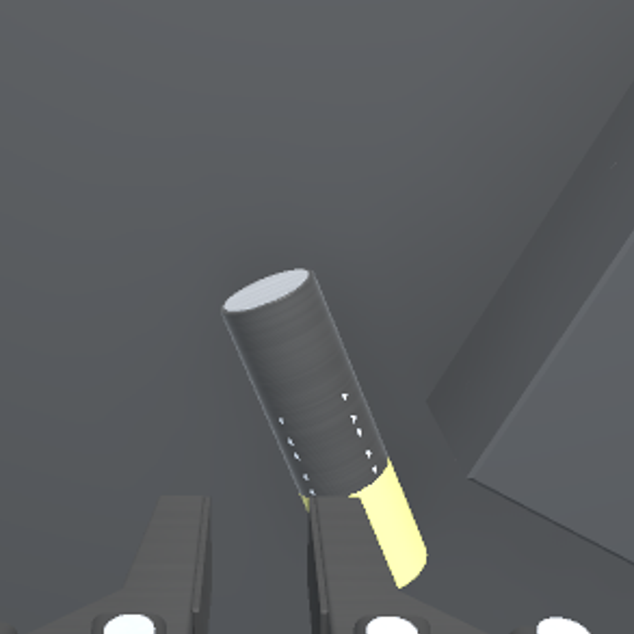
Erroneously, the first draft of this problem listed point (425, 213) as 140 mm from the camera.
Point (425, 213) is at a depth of 193 mm.
